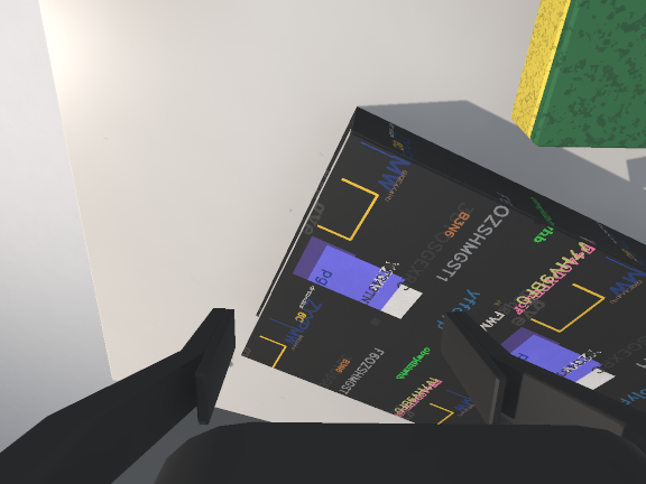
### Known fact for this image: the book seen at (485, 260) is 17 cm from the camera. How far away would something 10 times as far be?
170 cm

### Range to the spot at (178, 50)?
~16.7 cm

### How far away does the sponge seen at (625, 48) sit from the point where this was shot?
~11.9 cm

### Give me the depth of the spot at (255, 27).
~15.8 cm

